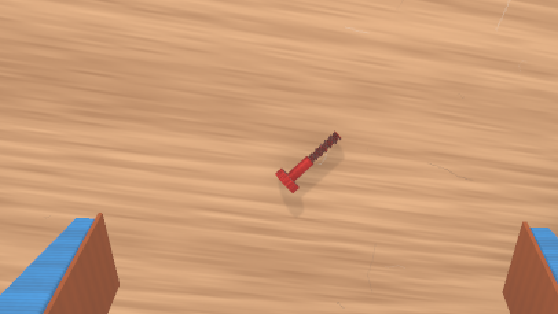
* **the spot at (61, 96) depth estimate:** 147 millimeters.
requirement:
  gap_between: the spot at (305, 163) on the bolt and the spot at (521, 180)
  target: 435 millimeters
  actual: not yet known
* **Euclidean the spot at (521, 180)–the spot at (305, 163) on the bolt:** 63 millimeters.
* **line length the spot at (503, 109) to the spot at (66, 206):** 121 millimeters.
